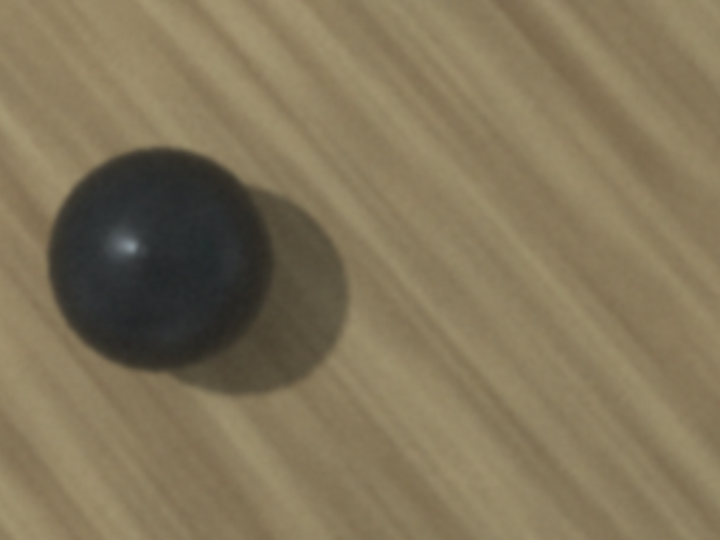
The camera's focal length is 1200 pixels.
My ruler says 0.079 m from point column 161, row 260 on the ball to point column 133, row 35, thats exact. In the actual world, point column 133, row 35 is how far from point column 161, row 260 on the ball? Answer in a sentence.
Point column 161, row 260 on the ball and point column 133, row 35 are 0.079 m apart.
